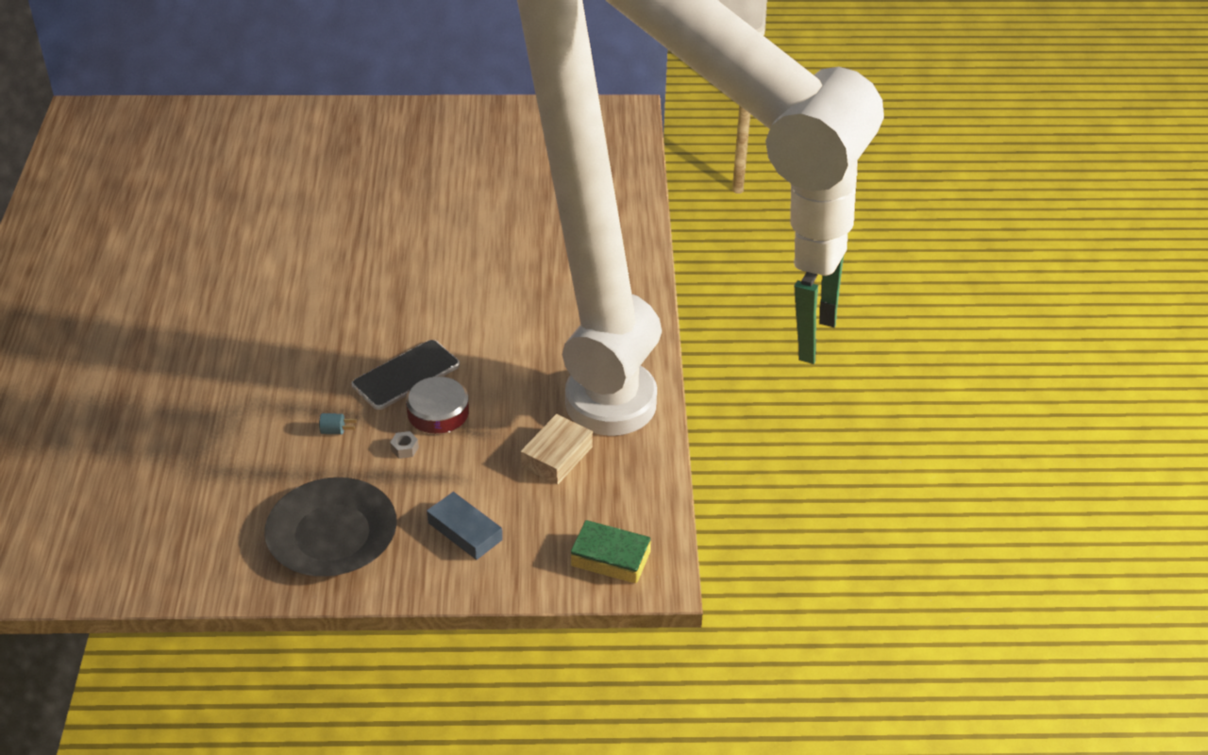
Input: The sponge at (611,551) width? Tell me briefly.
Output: About 0.06 meters.
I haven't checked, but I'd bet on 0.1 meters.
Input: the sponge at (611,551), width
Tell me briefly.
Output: The sponge at (611,551): about 0.06 meters.
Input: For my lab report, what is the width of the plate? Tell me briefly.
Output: I'd estimate 0.16 meters.
